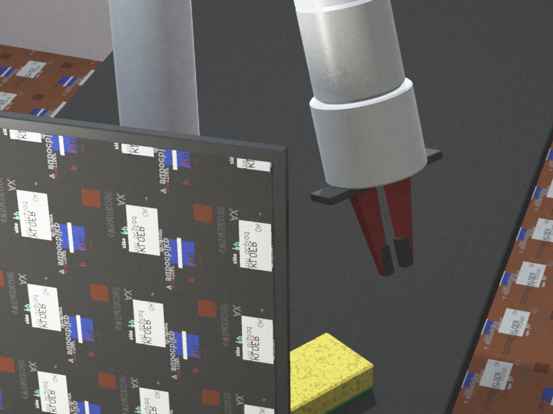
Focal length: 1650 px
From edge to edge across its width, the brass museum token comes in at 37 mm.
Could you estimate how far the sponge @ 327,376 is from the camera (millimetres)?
1583 mm

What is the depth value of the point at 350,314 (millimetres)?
1722 mm

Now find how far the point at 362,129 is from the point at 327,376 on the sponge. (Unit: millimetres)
499 mm

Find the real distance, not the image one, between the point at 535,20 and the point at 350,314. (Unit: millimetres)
734 mm

